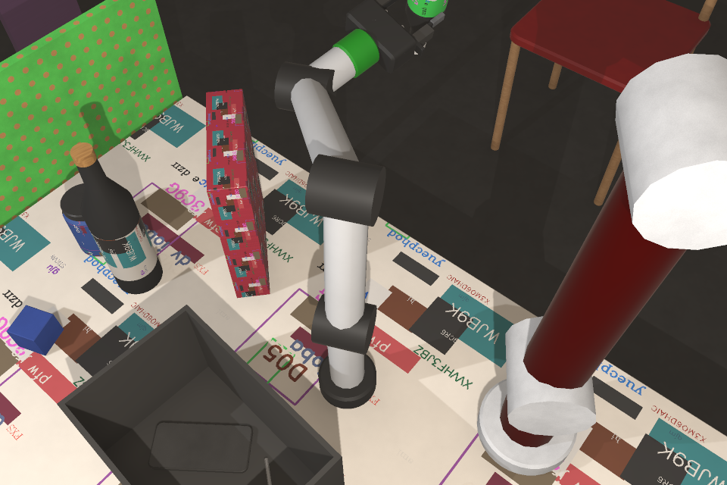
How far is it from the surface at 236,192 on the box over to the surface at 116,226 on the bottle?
about 0.207 m

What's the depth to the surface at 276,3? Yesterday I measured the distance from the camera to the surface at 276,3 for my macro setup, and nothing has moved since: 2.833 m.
2.833 m

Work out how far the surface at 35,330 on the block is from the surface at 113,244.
about 0.181 m

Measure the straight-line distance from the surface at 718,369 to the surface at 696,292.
about 0.239 m

